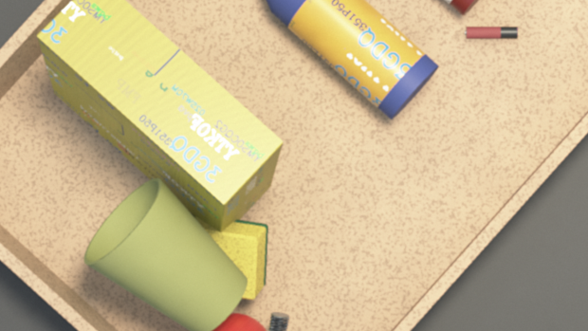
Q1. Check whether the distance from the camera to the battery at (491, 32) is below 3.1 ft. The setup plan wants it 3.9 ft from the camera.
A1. no

